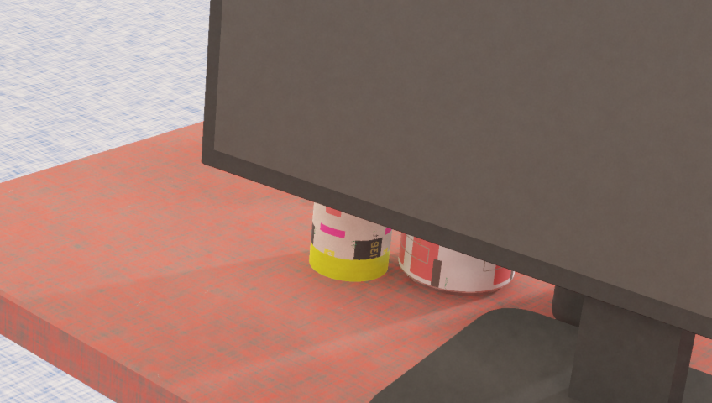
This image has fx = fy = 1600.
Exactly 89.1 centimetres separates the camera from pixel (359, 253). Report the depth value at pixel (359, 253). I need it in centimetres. 89.1 centimetres
